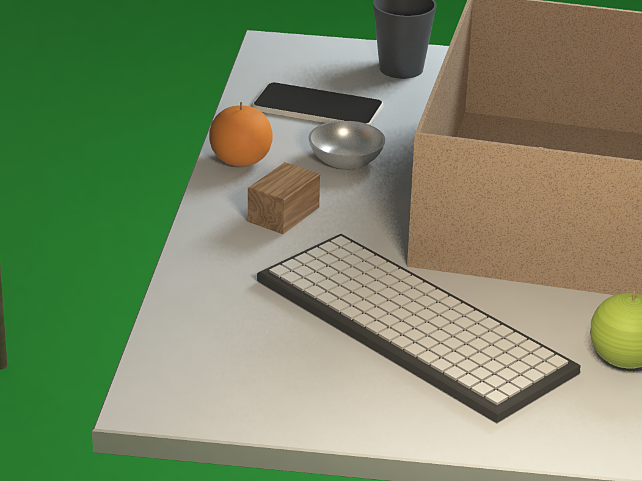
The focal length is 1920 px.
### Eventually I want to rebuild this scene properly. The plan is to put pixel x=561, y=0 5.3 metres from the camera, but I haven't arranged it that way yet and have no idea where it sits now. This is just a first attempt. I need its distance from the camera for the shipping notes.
Seen from the camera, pixel x=561, y=0 lies at a depth of 4.81 metres.

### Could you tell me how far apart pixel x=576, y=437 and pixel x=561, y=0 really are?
Measured point to point, pixel x=576, y=437 and pixel x=561, y=0 are 3.03 metres apart.

